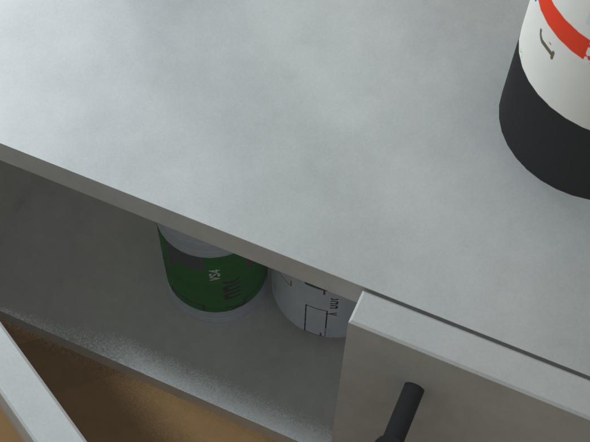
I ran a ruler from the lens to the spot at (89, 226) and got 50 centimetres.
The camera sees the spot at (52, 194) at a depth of 51 centimetres.
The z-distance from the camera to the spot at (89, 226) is 50 centimetres.
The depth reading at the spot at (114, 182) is 32 centimetres.
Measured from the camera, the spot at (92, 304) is 48 centimetres away.
